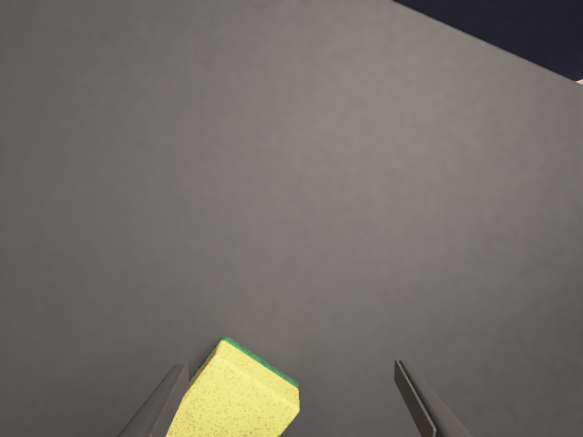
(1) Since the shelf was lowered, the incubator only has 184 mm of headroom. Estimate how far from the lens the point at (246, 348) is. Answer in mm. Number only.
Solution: 240
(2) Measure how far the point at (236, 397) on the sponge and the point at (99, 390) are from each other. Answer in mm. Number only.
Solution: 117
